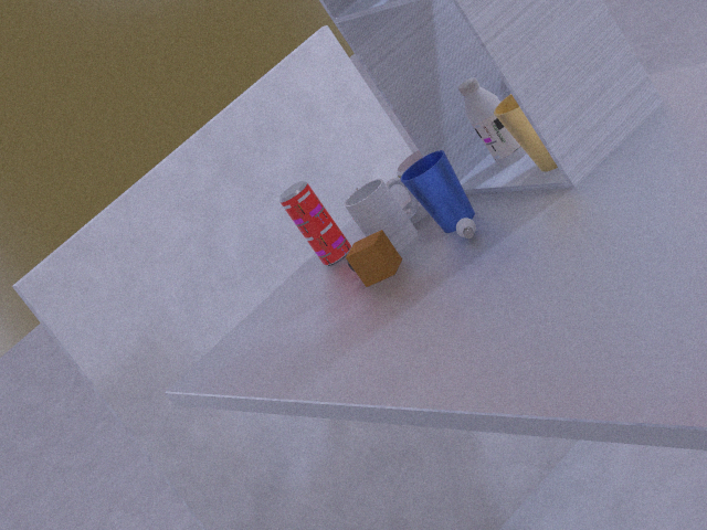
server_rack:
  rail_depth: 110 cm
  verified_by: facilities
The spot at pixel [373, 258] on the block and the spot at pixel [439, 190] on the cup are 14 cm apart.
